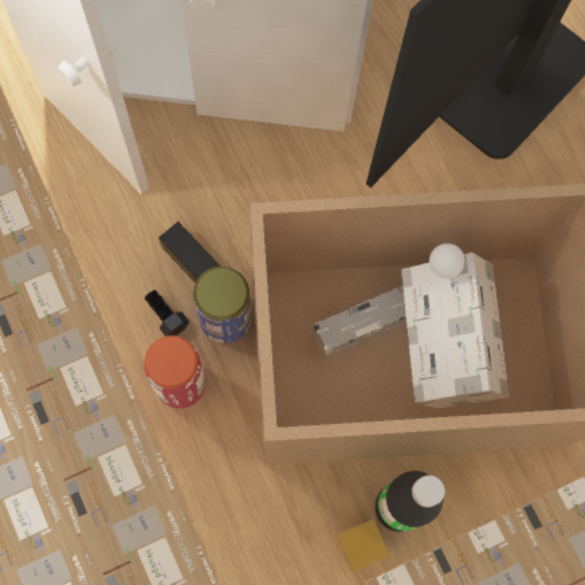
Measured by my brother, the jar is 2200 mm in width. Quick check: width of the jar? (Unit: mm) Roughly 60 mm. The 2200 mm figure must have the wrong number or unit.
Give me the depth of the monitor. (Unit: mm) It's roughly 1024 mm from the lens.
